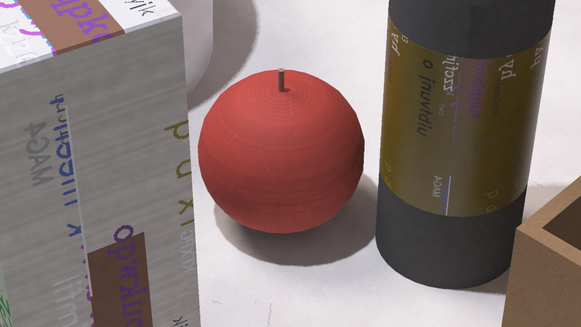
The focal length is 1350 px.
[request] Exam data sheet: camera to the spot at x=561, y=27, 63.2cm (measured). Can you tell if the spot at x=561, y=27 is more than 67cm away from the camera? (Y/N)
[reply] N
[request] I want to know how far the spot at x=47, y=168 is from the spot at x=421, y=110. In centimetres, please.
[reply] about 16.6cm
